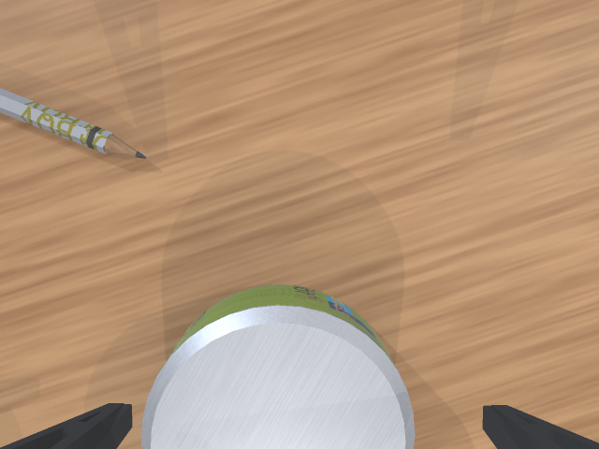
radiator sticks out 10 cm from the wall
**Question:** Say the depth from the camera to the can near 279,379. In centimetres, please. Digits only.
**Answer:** 13.3

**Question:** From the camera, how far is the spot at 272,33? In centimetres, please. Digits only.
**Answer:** 15.6

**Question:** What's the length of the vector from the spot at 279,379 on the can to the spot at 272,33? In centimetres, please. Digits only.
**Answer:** 11.5

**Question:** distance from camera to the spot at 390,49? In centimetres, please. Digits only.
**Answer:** 15.8

